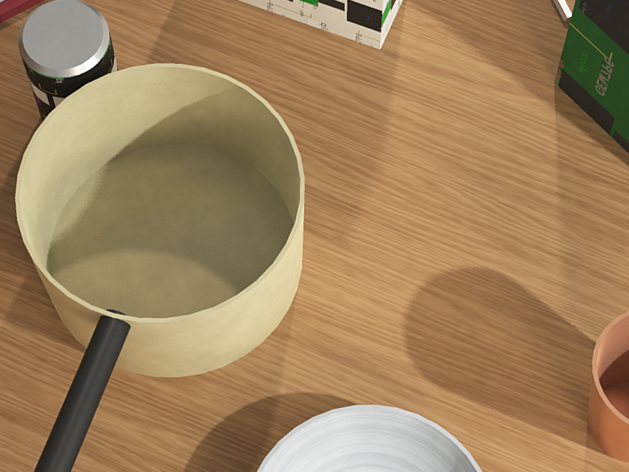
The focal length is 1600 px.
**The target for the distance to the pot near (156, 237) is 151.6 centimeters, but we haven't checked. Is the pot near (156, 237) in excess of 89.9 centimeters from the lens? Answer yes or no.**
yes

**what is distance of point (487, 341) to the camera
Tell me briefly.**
118 centimeters.

